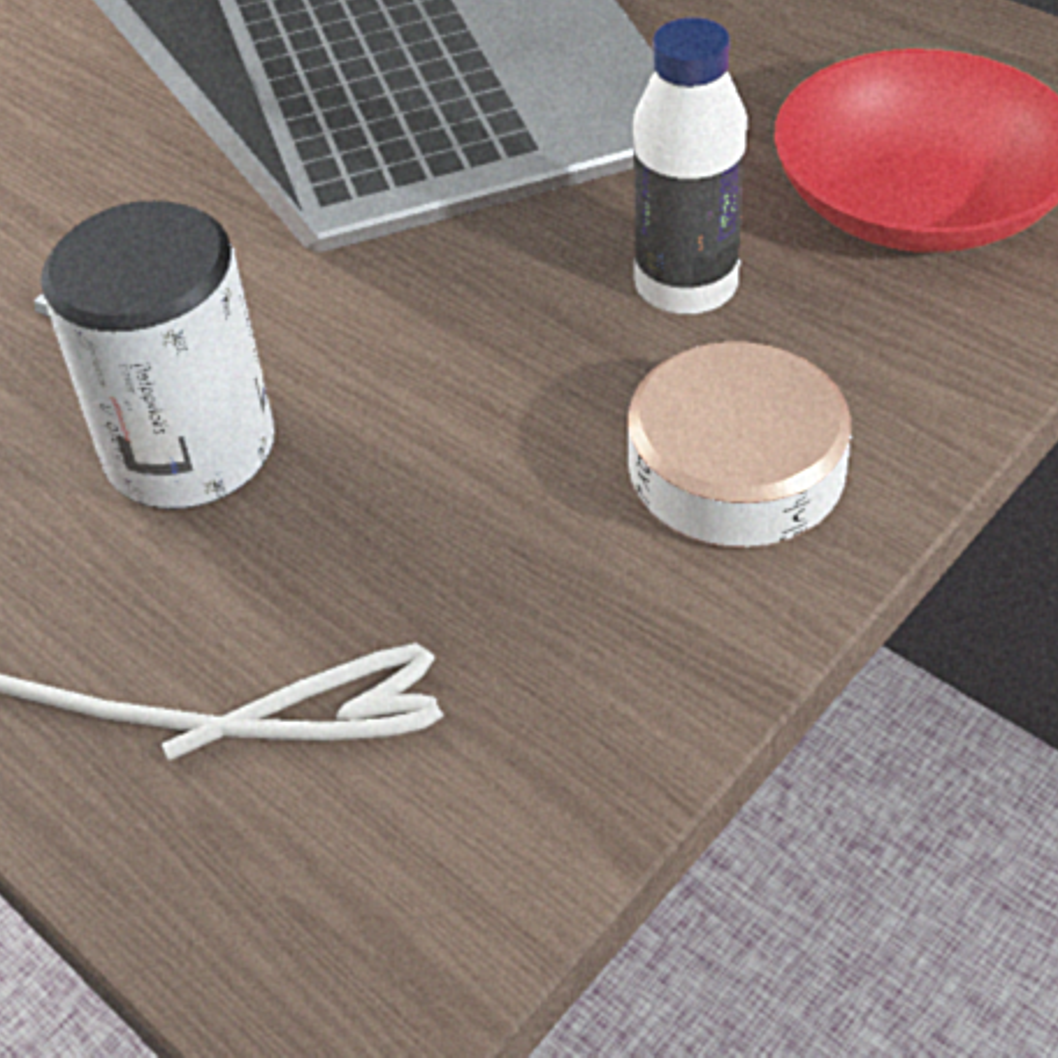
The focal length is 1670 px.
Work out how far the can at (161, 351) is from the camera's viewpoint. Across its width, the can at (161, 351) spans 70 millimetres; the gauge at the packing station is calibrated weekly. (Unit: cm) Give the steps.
Real size = 7.0 cm (as stated)
Endpoints: (73, 376), (251, 331)
Size in the image = sqrt((251 - 73)^2 + (376 - 331)^2) = 184 px
Distance from the camera = focal length * real size / size in the image = 1670 * 7.0 / 184 = 63.5 cm
